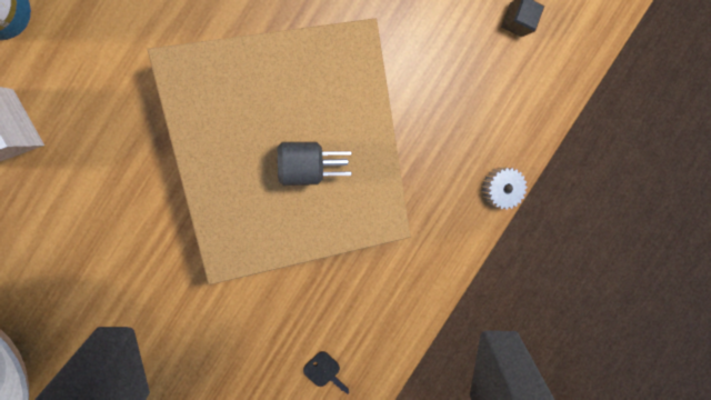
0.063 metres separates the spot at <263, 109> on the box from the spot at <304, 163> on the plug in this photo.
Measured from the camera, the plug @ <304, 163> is 0.303 metres away.
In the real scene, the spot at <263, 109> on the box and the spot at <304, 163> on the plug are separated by 0.063 metres, point to point.
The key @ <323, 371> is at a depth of 0.424 metres.
